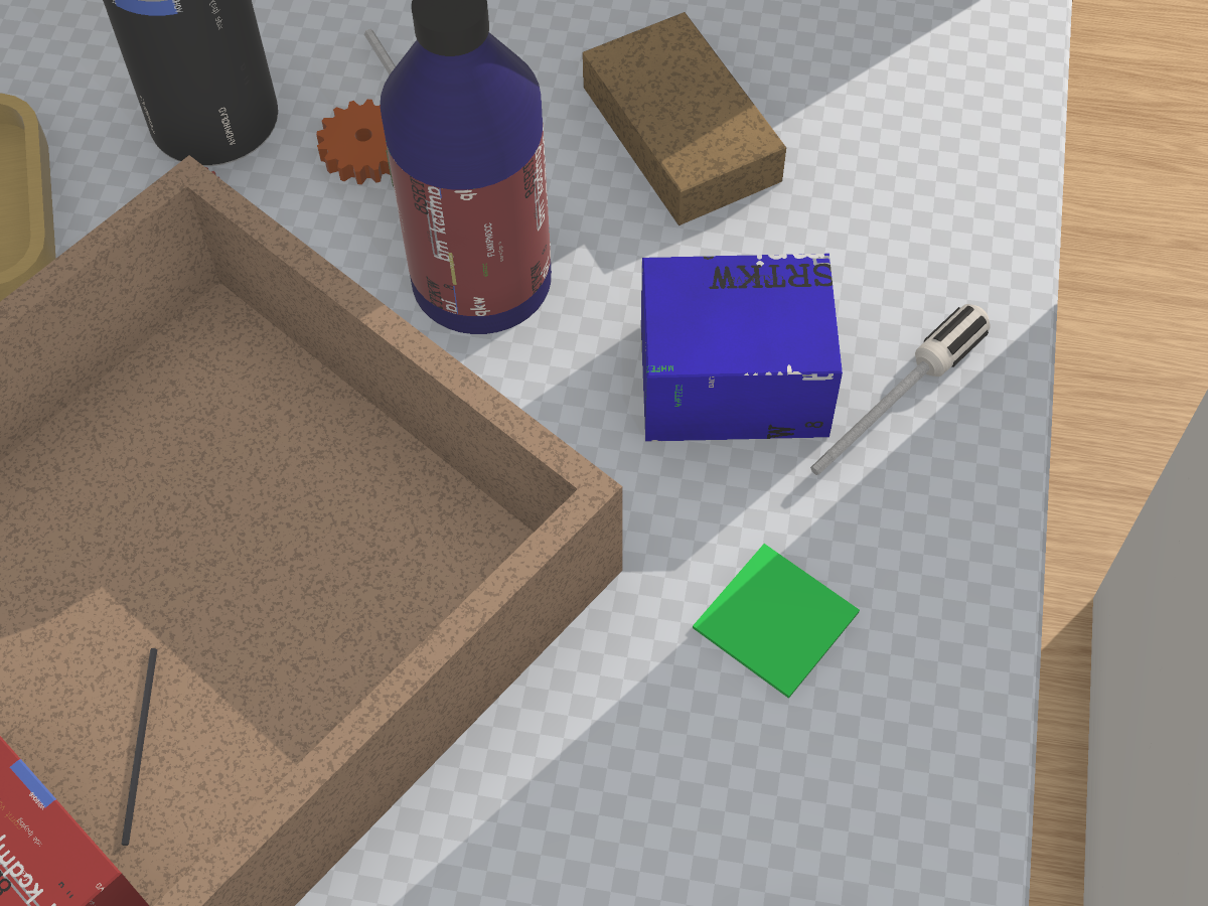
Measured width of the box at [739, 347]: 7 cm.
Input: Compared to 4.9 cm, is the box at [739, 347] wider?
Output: yep
